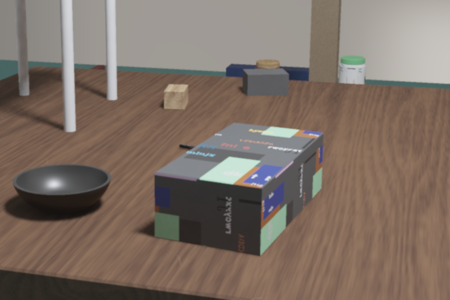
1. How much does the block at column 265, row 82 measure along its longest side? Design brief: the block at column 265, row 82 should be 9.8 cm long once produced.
Around 6.4 cm
